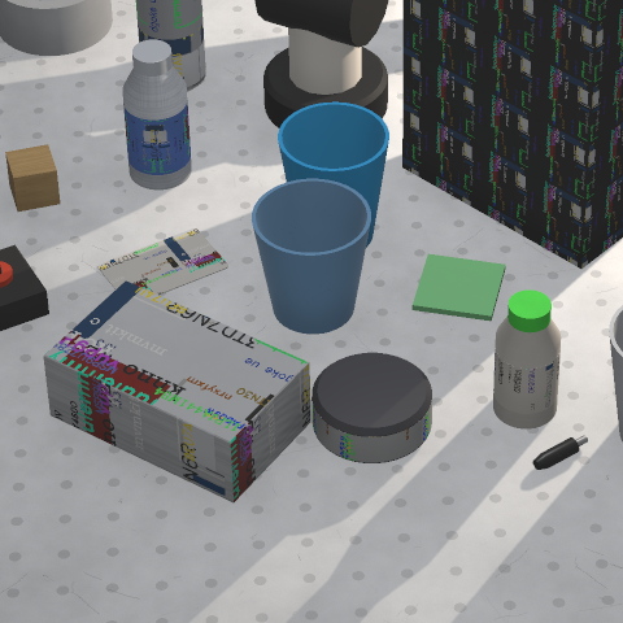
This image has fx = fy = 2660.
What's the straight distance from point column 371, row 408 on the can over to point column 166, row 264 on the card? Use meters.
0.25 meters
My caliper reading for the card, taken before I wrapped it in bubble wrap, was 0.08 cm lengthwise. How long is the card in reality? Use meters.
I think there's been a mix-up: it looks like 0.08 meters, not 0.08 cm.
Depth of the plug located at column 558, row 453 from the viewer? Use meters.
1.86 meters
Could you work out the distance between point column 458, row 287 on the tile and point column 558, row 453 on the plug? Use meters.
0.19 meters
